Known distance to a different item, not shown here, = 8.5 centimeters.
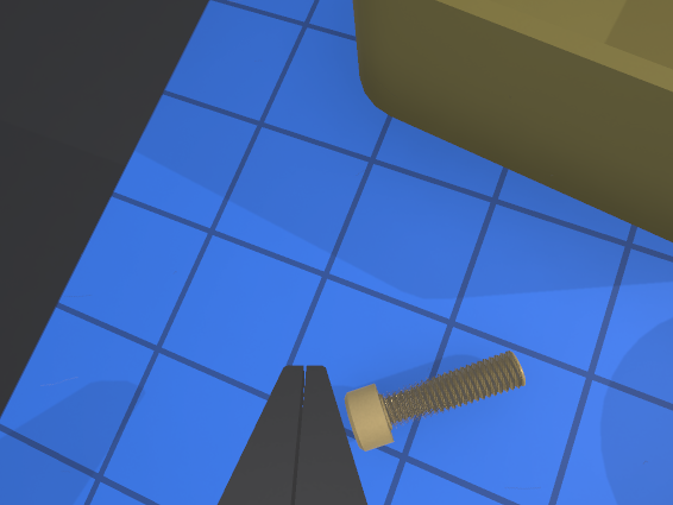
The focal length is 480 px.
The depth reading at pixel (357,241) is 17.7 centimeters.
